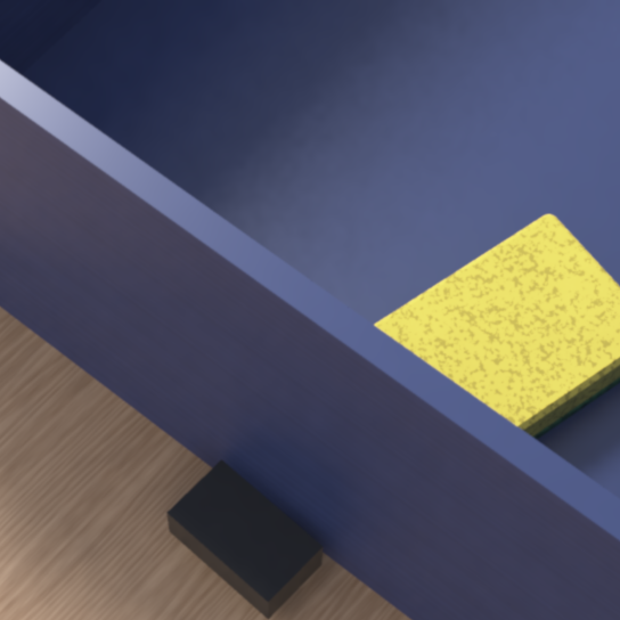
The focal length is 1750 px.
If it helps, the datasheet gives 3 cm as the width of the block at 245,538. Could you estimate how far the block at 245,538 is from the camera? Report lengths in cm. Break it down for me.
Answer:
True span ≈ 3.0 cm (from the question)
Opposite edges: (214, 571), (273, 505)
Apparent span = √((273 - 214)² + (571 - 505)²) = 89 px
Depth = focal length × true span / apparent span = 1750 × 3.0 / 89 = 59.0 cm
